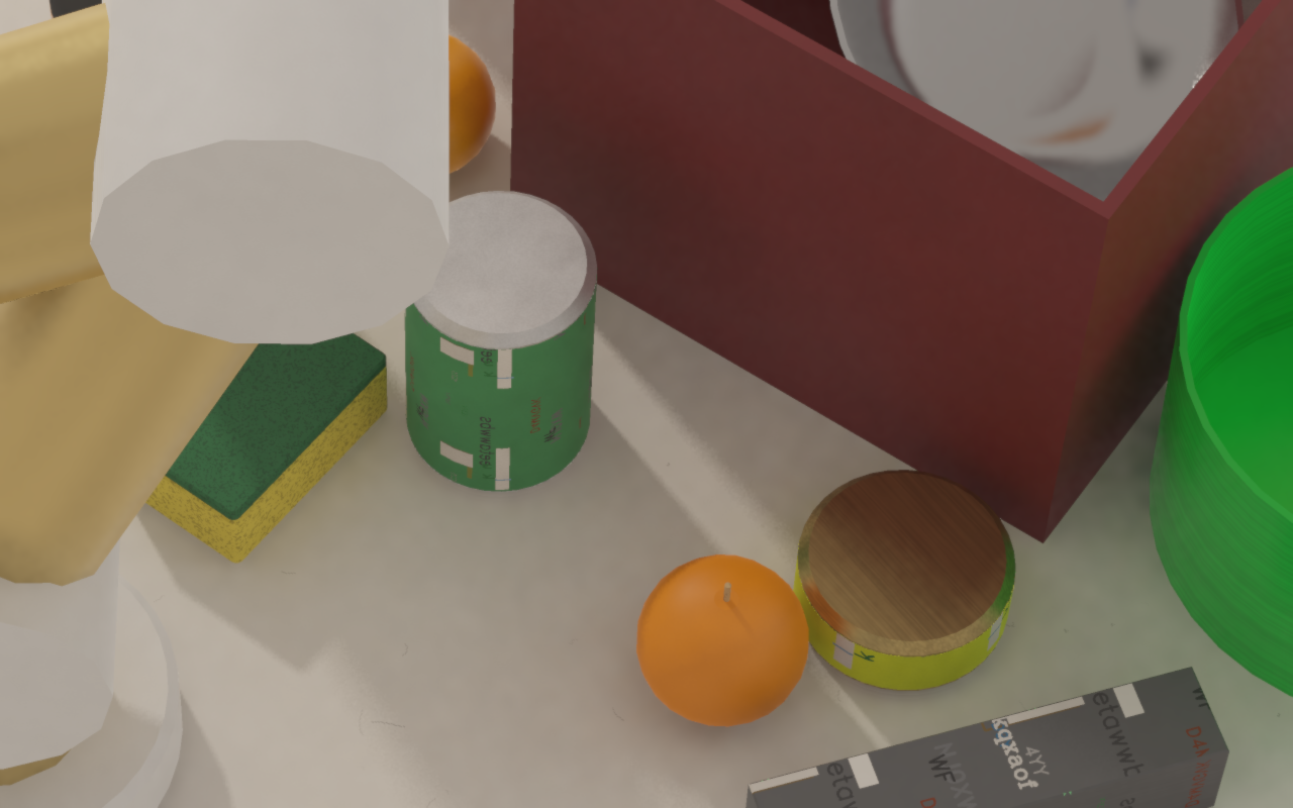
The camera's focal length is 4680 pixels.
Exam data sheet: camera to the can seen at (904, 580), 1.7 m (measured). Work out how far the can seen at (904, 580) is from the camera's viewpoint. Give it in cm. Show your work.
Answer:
Depth ≈ 170.0 cm, as given
Answer: 170.0 cm
